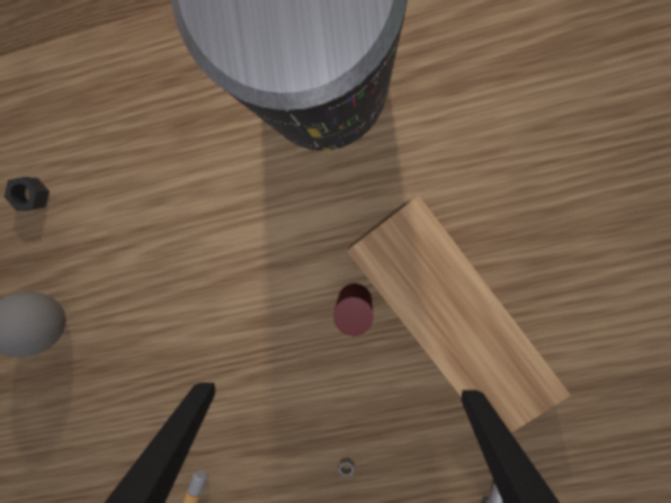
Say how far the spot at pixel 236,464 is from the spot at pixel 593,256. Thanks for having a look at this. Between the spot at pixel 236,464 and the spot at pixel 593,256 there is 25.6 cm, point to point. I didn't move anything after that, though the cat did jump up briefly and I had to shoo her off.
25.6 cm.
